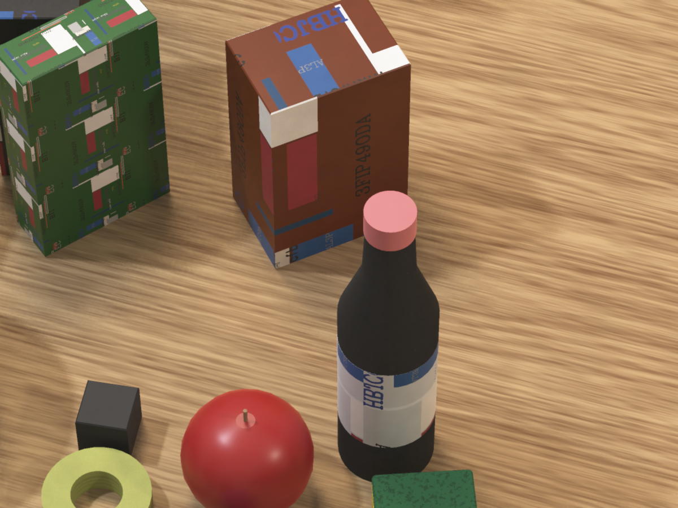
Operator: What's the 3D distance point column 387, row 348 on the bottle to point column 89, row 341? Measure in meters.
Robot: 0.26
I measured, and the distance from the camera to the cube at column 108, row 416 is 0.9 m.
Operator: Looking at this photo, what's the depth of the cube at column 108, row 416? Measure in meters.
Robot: 0.9
